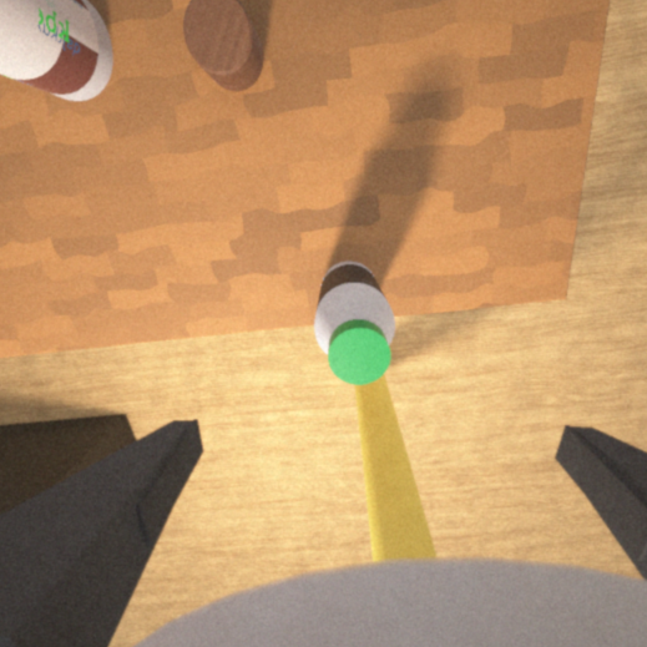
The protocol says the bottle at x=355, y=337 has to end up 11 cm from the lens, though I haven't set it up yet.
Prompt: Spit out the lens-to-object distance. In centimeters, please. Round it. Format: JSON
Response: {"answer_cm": 15}

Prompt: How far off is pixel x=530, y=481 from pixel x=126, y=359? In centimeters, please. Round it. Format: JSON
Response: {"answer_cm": 144}

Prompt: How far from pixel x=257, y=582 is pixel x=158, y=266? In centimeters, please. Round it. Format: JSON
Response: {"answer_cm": 161}

